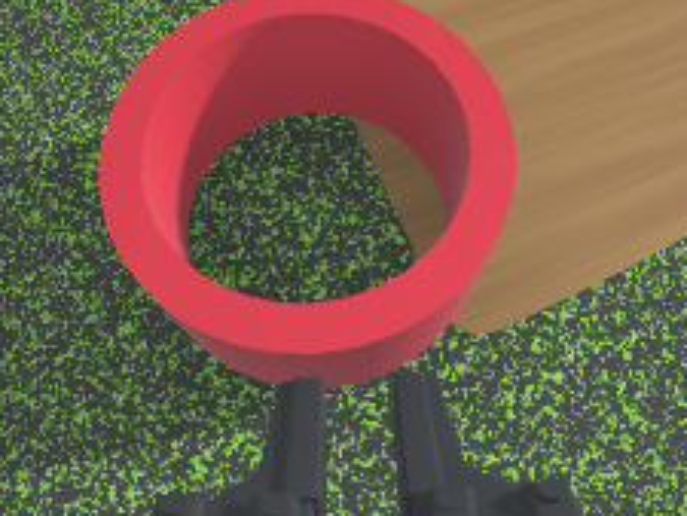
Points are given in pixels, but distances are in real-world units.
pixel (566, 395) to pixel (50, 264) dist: 155 mm.
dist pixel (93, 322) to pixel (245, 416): 53 mm.
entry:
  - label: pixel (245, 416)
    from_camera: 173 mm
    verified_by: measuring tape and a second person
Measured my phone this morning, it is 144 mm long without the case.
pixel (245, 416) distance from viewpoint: 173 mm.
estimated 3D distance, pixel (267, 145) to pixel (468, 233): 86 mm.
